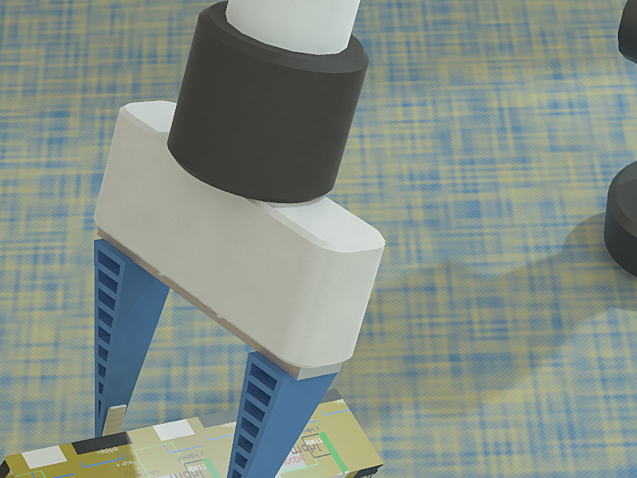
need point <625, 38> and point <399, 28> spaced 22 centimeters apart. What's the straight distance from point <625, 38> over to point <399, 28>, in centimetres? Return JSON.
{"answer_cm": 26.5}

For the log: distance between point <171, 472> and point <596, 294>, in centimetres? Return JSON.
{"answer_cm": 40.8}

